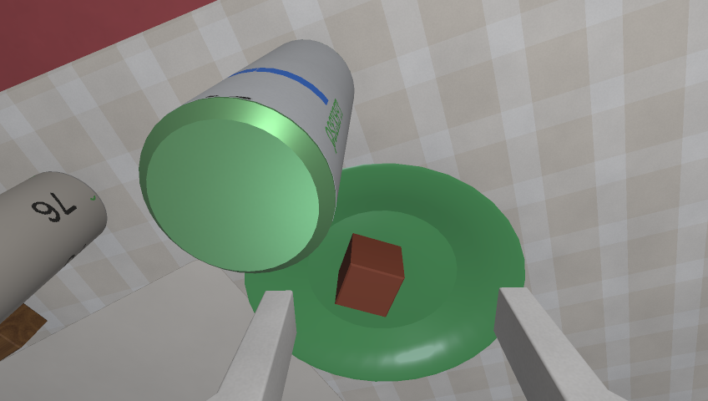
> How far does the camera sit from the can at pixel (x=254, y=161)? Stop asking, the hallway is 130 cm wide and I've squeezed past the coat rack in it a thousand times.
9.5 cm
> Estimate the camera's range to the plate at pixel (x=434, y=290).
28 cm
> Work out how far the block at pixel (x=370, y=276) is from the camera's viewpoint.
23.2 cm
